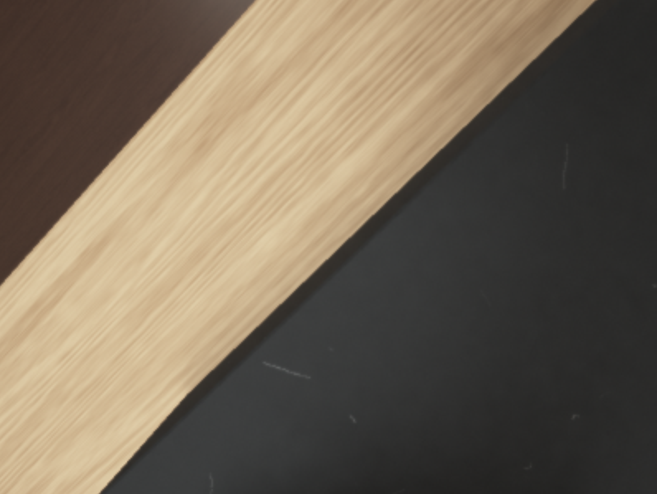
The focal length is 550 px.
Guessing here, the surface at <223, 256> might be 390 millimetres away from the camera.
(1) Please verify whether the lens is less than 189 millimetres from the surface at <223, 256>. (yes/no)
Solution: No.
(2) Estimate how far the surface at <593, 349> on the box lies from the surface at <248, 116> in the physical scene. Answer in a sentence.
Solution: The distance is about 163 millimetres.
